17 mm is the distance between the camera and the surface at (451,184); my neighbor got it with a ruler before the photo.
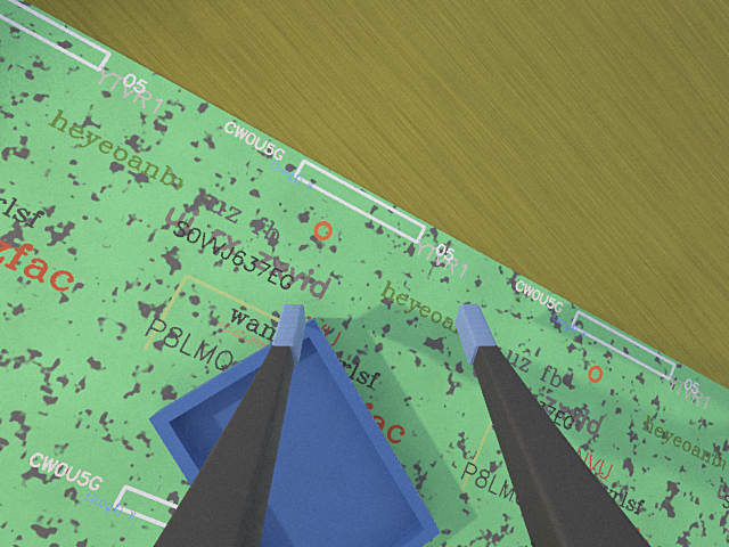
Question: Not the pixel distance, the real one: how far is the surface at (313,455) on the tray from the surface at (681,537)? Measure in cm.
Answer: 21.7 cm

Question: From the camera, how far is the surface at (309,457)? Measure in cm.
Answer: 15 cm

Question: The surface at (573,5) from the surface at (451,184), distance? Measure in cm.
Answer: 13.4 cm

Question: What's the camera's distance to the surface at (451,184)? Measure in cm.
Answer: About 17.1 cm, going by the photo. Is 17 mm a typo?

